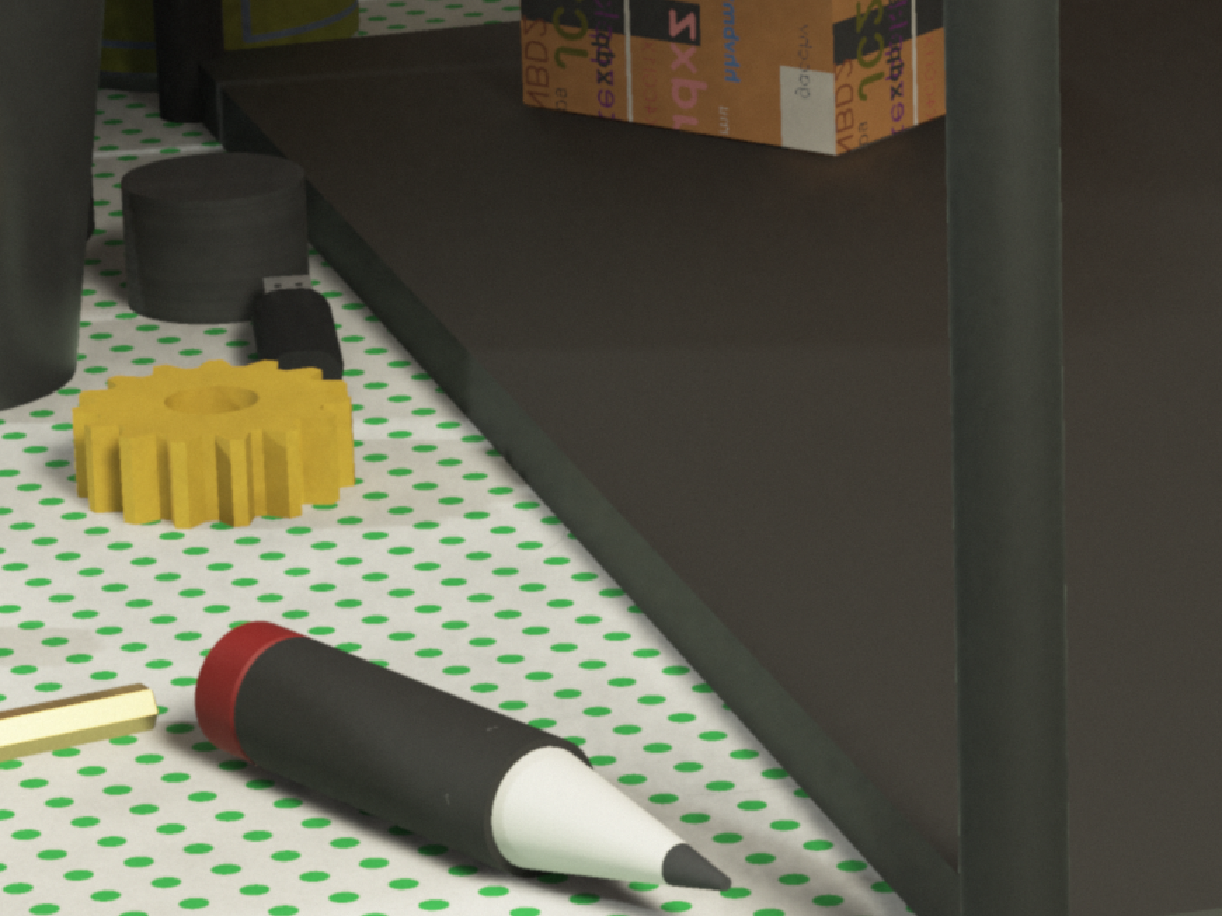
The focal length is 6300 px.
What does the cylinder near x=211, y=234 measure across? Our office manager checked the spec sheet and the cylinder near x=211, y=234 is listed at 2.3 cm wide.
2.3 cm

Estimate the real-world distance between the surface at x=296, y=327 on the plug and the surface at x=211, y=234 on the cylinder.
3 cm

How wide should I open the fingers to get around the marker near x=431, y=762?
1.4 cm

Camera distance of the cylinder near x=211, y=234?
78.8 cm

